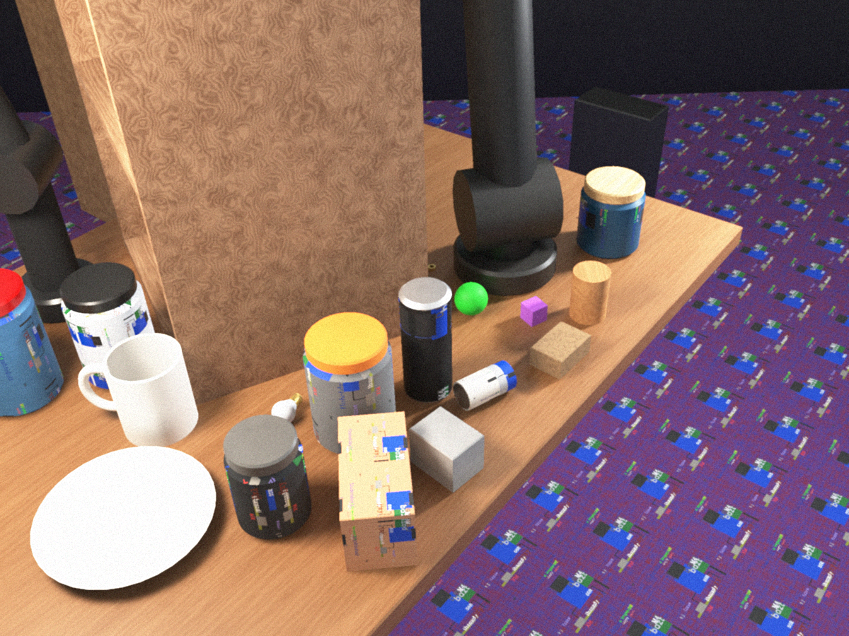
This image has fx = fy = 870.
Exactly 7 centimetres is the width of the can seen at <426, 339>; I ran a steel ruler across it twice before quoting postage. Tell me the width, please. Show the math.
Real size = 7.0 cm, as given
So the width is 7.0 cm.
